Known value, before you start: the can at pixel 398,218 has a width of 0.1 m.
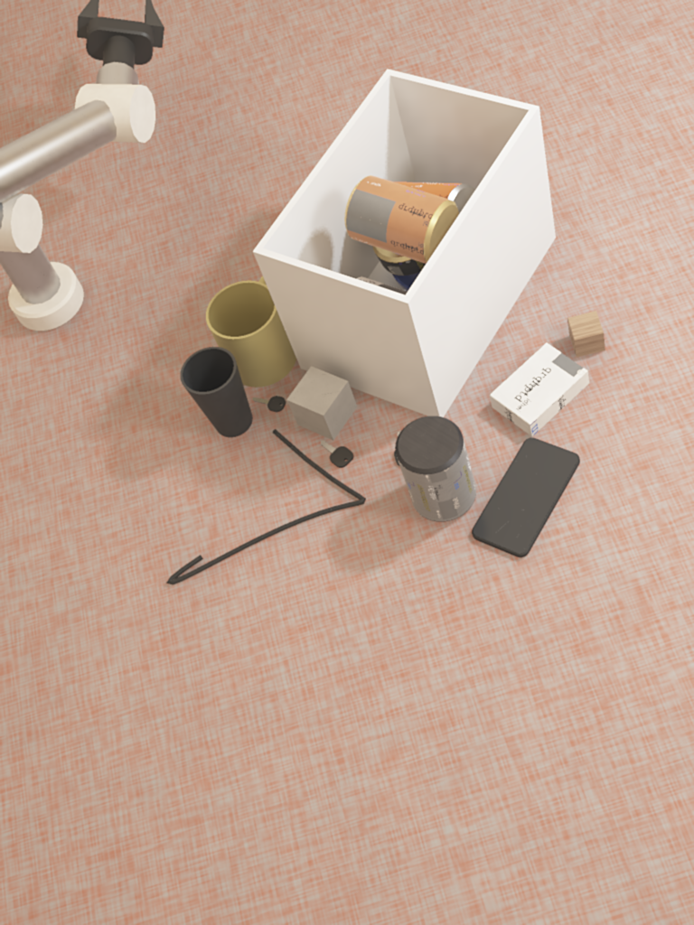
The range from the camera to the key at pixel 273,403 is 2.3 m.
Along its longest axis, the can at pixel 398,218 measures 0.16 m.
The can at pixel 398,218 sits 2.05 m from the camera.
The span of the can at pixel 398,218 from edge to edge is 0.1 m.
